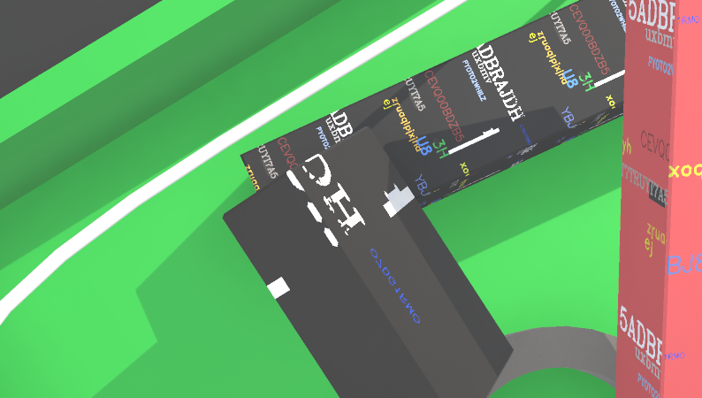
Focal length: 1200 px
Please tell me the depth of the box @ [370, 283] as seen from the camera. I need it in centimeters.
34.3
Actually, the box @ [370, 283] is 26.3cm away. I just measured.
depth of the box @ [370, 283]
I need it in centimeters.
26.3
